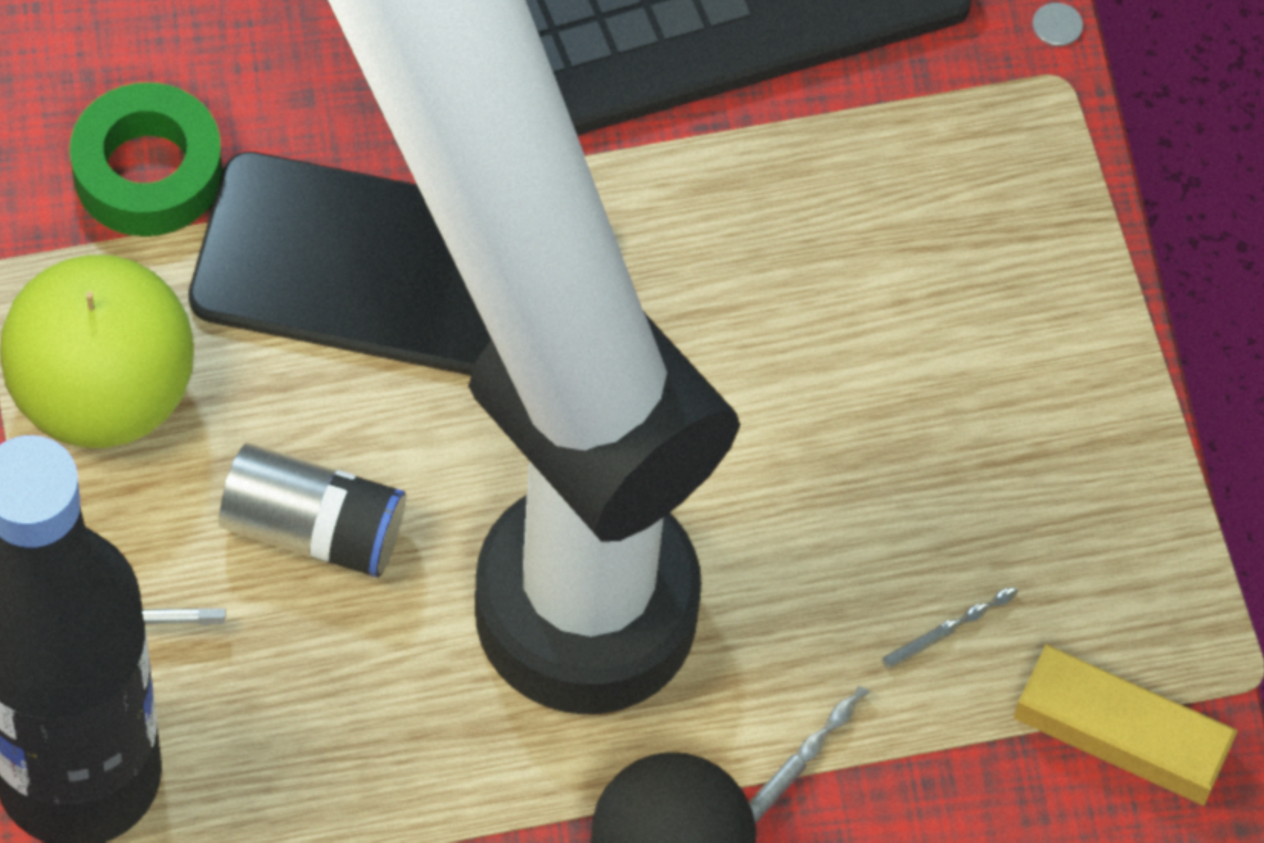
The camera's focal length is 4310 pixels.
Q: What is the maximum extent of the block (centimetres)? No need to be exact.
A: My estimate is 7 centimetres.
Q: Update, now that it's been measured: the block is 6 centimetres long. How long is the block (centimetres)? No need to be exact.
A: The stated value is 6 centimetres.
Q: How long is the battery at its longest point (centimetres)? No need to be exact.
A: 5 centimetres.
